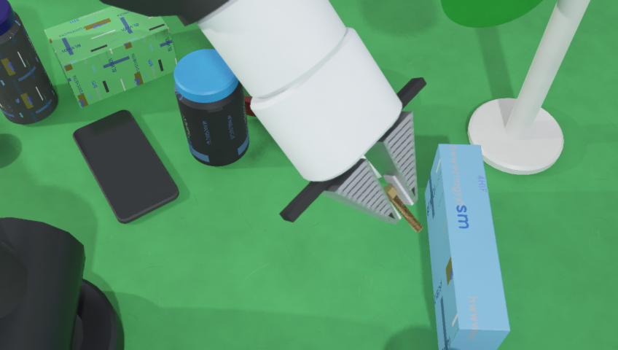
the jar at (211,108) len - 12.9 cm
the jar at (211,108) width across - 6.7 cm
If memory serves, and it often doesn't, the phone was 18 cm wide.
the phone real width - 6.9 cm
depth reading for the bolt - 40.1 cm
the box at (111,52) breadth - 12.7 cm
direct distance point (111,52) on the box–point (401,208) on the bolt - 44.8 cm
